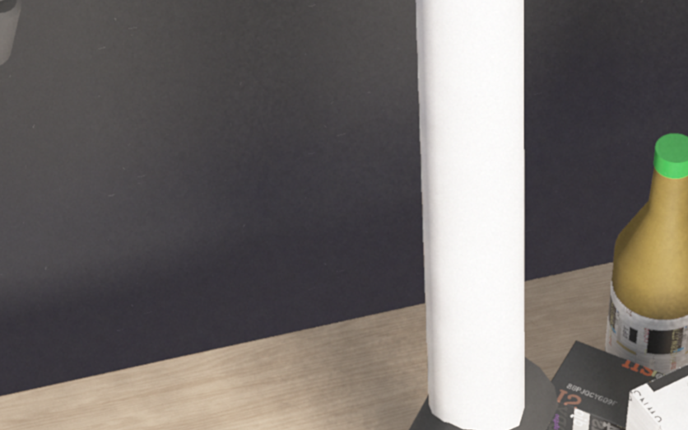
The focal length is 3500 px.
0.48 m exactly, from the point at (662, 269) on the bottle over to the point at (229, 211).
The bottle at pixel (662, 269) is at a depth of 2.63 m.
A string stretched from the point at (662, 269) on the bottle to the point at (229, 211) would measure 0.48 m.
